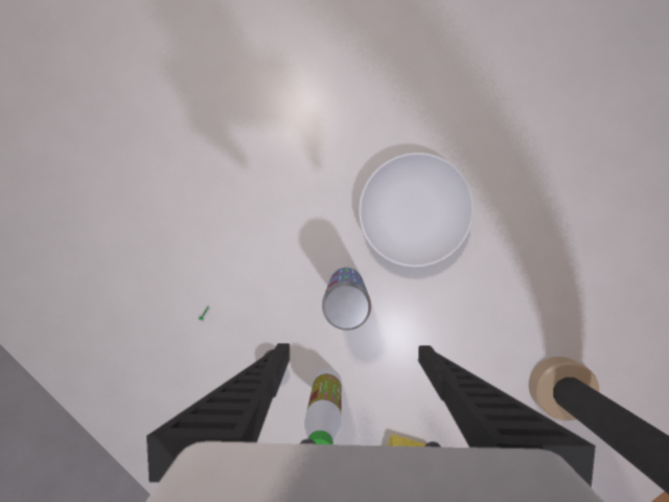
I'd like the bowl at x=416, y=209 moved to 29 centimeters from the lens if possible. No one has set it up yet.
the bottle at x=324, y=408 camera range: 31.9 centimeters
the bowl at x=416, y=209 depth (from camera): 39 centimeters
